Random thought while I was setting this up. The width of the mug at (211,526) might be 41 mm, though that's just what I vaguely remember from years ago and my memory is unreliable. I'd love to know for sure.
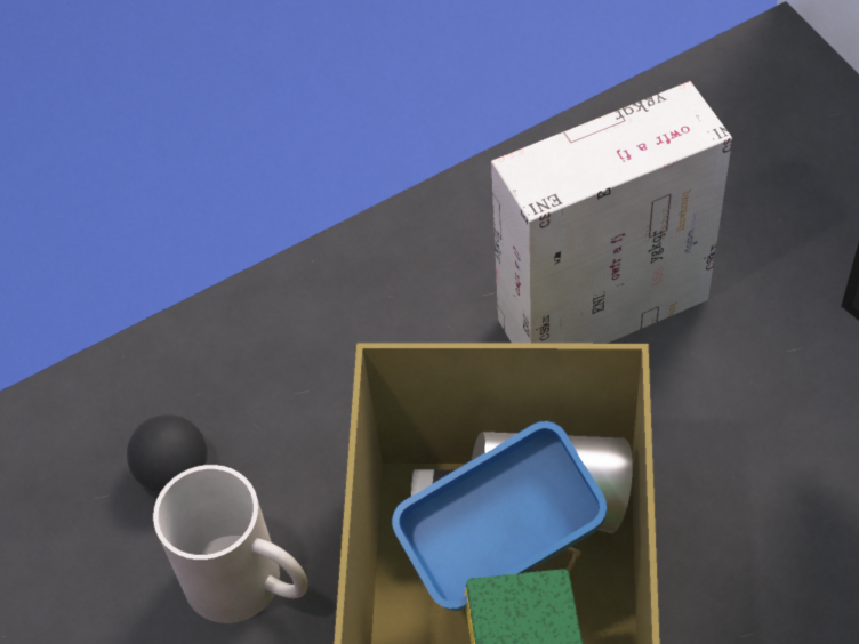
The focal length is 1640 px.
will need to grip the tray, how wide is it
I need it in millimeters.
82
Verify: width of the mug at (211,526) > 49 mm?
Yep.
